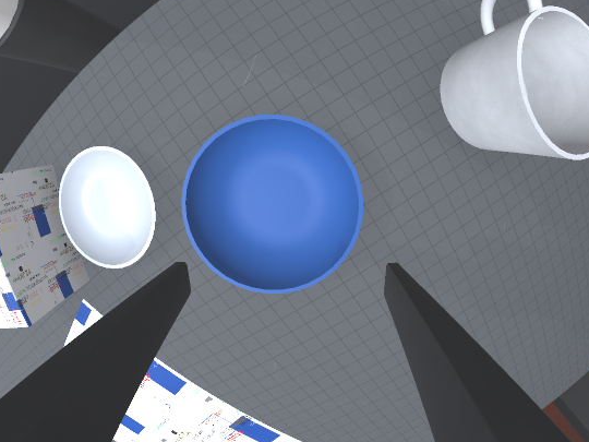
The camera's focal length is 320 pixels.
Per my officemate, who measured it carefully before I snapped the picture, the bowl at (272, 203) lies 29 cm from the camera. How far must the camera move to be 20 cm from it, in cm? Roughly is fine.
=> 9 cm
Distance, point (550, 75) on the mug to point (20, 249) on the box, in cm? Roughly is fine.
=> 52 cm
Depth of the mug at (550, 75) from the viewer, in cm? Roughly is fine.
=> 21 cm
